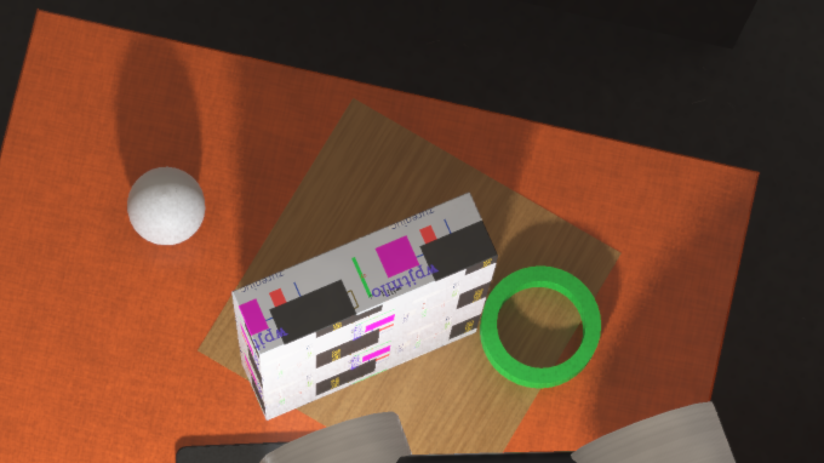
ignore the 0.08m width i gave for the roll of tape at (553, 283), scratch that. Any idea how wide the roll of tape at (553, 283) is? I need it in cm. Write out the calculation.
Depth ≈ 229.6 cm
Edges: (480, 326), (600, 326)
Span in the image = 600 − 480 = 120 px
Focal length ≈ 2690 px
Actual span = depth × span in the image / focal length = 229.6 × 120 / 2690 = 10.2 cm
